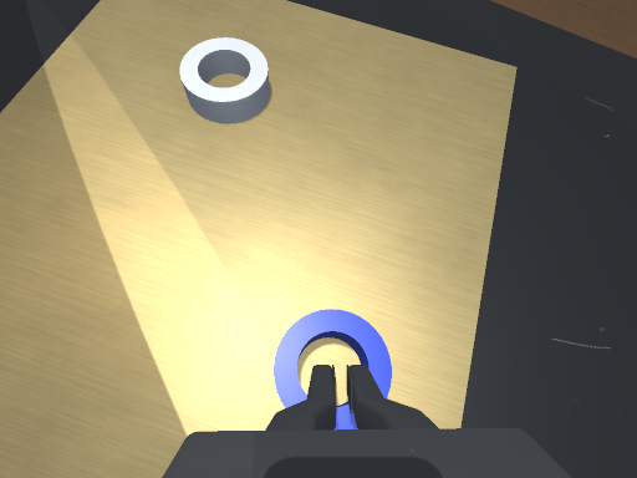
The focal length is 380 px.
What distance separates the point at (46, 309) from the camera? 19 cm
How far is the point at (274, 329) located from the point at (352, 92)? 17 cm
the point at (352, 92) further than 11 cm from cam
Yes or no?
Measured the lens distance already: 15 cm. yes
